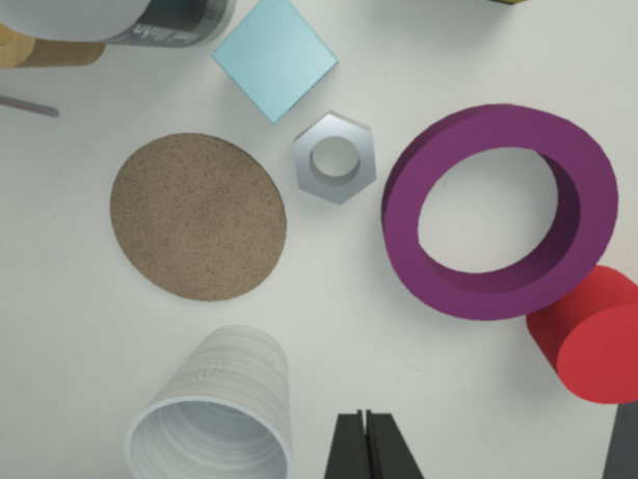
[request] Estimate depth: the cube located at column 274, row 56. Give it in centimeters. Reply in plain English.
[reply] Close to 17.3 centimetres.
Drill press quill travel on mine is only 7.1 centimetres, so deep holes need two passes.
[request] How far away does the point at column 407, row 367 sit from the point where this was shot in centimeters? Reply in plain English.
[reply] Roughly 27.4 centimetres from the viewpoint.
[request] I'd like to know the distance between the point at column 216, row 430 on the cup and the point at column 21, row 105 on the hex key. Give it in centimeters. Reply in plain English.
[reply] roughly 21.3 centimetres
